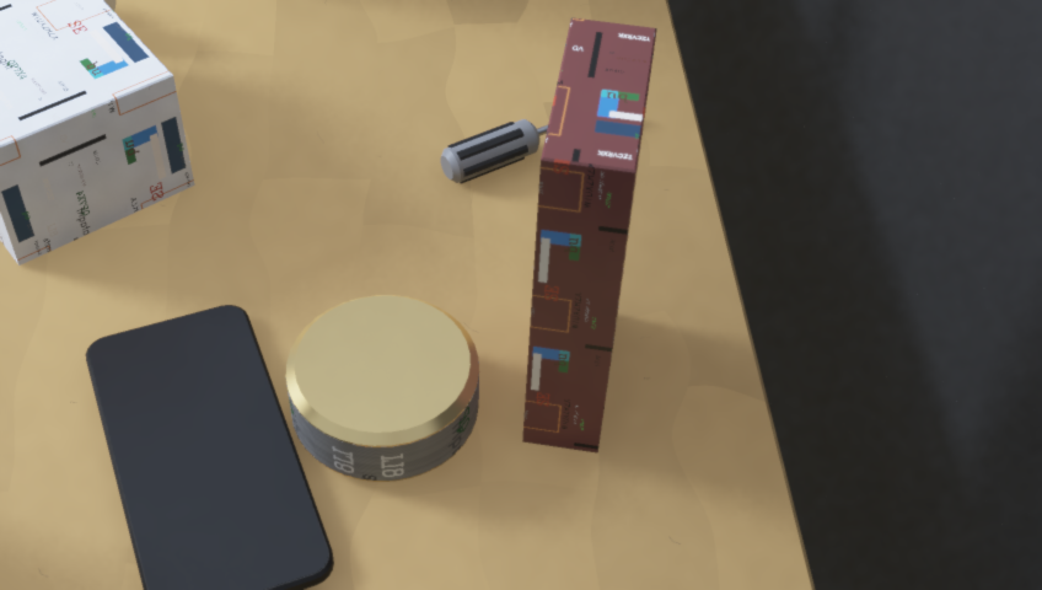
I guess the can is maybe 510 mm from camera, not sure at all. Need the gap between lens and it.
Around 592 mm
